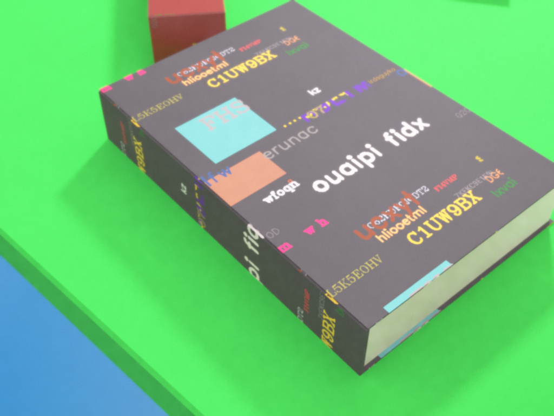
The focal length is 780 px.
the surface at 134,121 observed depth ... 40 centimeters
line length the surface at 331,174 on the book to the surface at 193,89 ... 9.7 centimeters
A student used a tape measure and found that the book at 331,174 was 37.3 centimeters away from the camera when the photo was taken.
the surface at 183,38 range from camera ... 47.1 centimeters
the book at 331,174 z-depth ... 37.3 centimeters
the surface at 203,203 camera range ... 37.9 centimeters
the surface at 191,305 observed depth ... 36.2 centimeters
